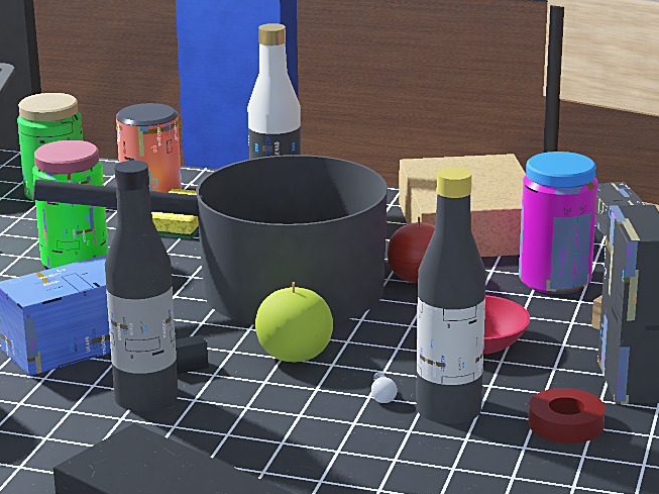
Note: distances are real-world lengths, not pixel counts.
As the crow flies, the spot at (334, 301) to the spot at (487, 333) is 16 cm.
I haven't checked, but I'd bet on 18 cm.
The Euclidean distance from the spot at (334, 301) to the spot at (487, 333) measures 16 cm.
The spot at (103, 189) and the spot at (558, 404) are 51 cm apart.
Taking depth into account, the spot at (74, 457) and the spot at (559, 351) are 51 cm apart.
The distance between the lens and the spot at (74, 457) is 138 cm.
